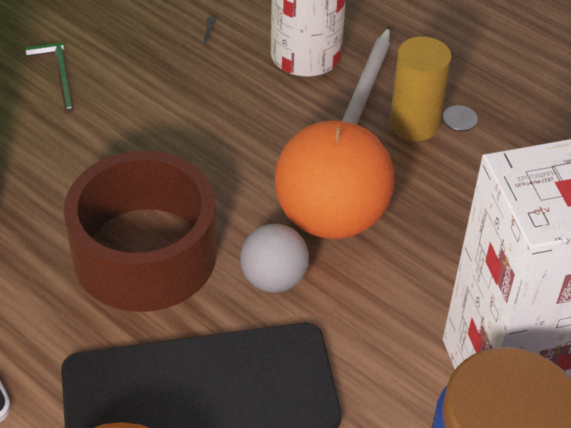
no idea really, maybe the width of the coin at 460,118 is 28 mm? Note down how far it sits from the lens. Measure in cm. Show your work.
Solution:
True size: about 2.5 cm
Opposite edges: (442, 118), (477, 118)
Apparent size = 477 - 442 = 35 px
Focal length: about 1170 px
Distance from the camera = focal length * true size / apparent size = 1170 * 2.5 / 35 = 83.6 cm
